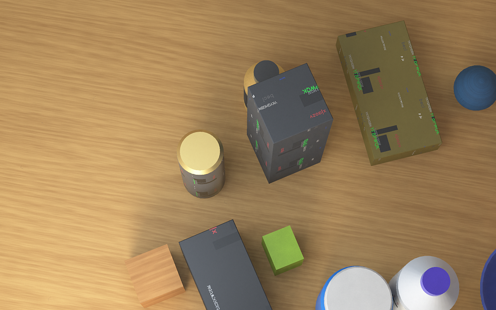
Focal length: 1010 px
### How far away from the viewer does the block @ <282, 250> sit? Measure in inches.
The depth is 46.7 inches.

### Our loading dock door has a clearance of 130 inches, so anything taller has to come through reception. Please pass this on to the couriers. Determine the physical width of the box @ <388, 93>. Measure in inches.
3.6 inches or so.

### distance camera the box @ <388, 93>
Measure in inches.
Its depth is about 49.4 inches.

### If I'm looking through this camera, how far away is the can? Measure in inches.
Roughly 44.4 inches.

